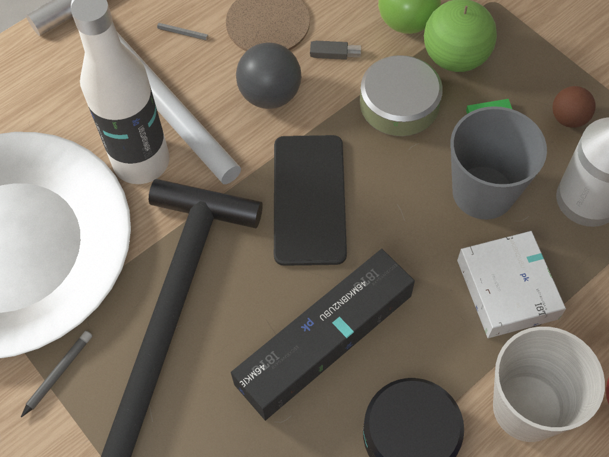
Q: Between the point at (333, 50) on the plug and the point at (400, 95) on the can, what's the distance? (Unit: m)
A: 0.107 meters
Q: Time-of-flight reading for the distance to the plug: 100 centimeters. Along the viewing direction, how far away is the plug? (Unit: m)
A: 1 meter
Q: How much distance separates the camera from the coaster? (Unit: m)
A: 1.03 meters
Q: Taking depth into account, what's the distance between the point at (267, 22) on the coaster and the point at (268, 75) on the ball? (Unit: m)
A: 0.136 meters
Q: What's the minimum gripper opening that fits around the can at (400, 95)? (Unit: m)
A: 0.086 meters
